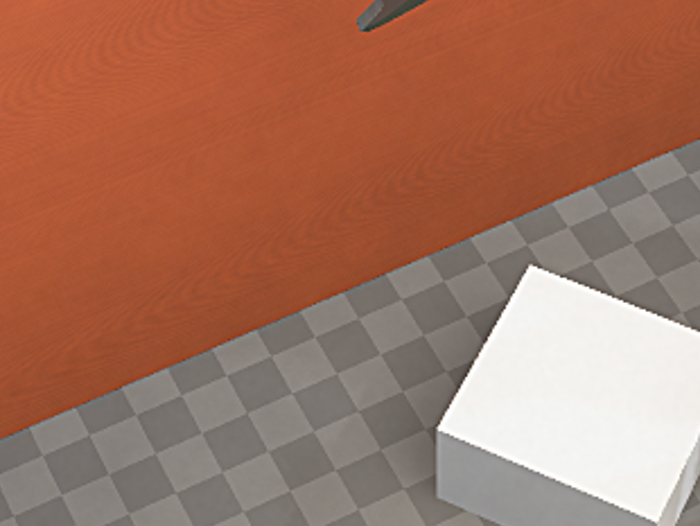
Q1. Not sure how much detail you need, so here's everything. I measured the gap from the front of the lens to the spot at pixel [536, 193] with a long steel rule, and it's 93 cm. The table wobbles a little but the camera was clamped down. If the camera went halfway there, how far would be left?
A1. That comes to 46.5 cm.

